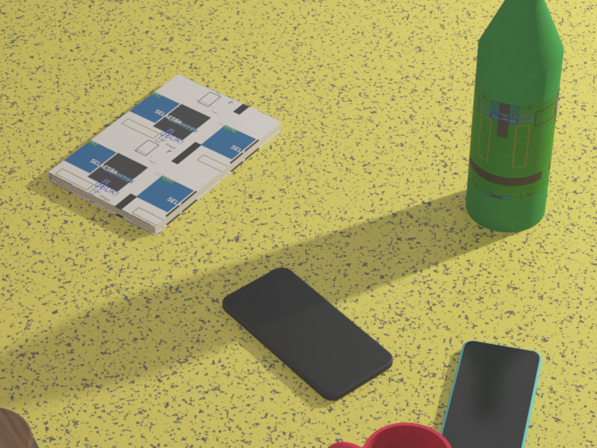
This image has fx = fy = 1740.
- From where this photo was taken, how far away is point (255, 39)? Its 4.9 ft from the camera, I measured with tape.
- 4.9 ft.
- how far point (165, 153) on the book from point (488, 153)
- 0.9 ft.
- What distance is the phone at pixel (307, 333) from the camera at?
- 4 ft.
